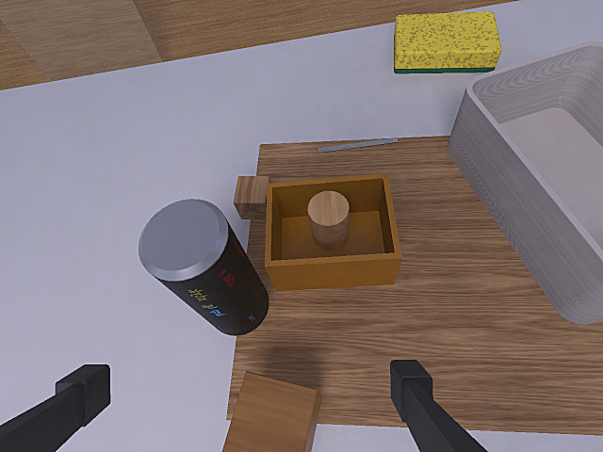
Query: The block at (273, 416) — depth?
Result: 24 cm.
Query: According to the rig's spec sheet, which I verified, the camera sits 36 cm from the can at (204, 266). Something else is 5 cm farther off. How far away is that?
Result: 41 cm.
